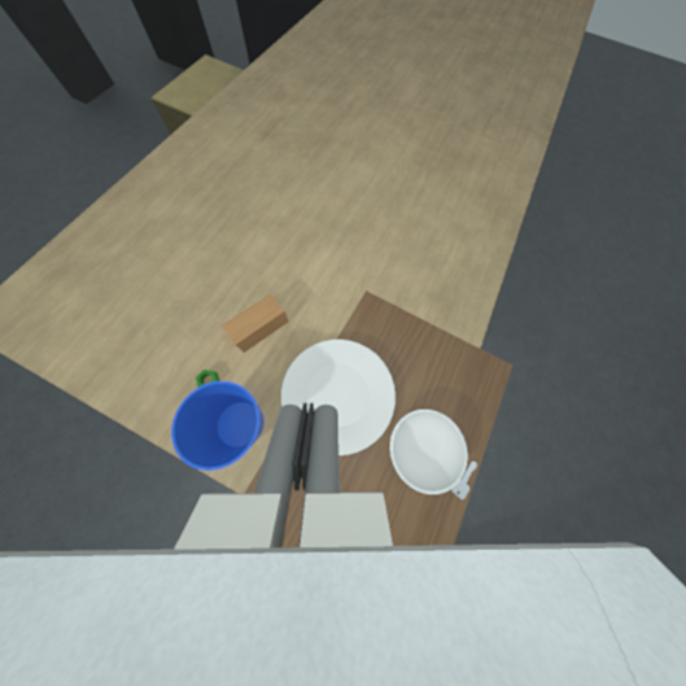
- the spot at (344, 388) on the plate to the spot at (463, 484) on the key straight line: 200 millimetres
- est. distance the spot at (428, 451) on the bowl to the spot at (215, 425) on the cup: 288 millimetres
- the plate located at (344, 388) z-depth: 359 millimetres
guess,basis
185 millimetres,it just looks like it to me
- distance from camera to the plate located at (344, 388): 359 millimetres
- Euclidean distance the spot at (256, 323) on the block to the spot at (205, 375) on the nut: 104 millimetres
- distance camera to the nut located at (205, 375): 351 millimetres
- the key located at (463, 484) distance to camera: 328 millimetres
